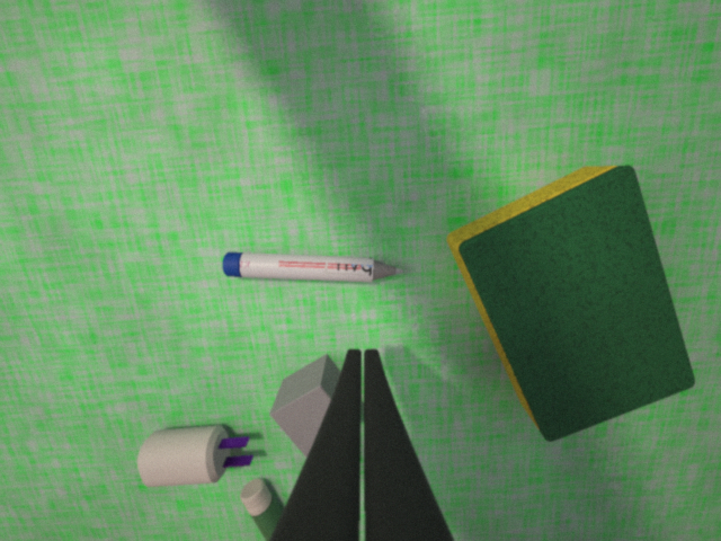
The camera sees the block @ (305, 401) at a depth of 16.1 cm.
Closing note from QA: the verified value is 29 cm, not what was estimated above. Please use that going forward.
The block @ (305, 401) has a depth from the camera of 29 cm.
